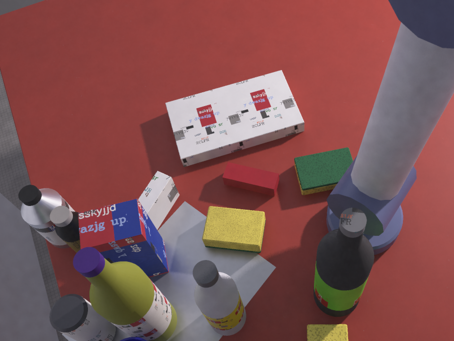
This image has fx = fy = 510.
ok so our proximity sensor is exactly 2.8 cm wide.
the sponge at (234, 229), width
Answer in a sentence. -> It's about 6.9 cm across.
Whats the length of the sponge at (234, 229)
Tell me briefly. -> Around 10.1 cm, longest side.
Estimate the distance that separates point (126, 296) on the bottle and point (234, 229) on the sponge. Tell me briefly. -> About 26.3 cm, straight-line.
